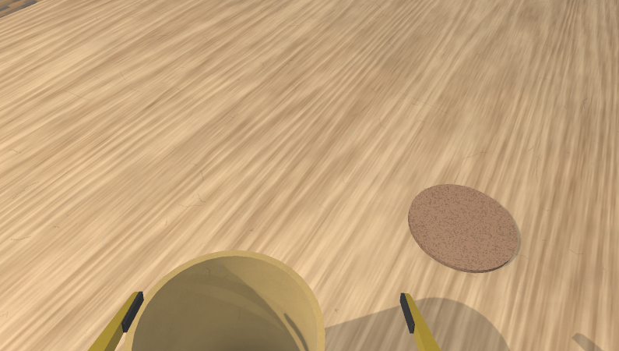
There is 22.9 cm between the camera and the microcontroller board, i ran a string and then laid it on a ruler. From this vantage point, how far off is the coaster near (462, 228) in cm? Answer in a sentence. The camera is 34.4 cm from the coaster near (462, 228).
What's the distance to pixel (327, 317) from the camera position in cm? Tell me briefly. About 29.2 cm.
